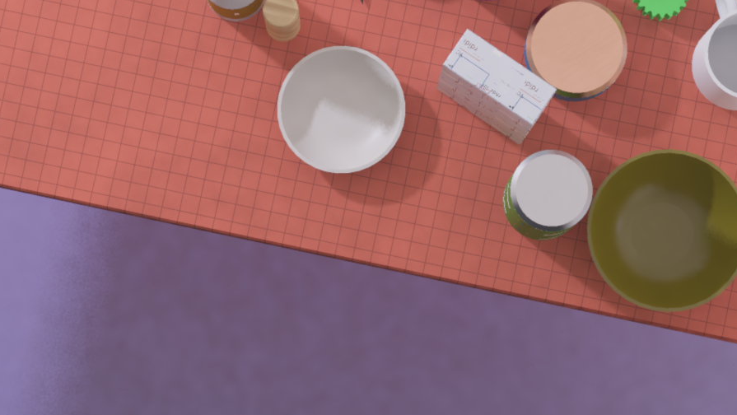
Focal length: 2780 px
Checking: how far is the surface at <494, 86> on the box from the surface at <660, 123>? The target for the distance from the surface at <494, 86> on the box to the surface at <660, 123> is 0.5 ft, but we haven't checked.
0.7 ft

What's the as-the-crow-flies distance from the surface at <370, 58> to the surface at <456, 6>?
0.3 ft

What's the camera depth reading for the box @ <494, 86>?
7.2 ft

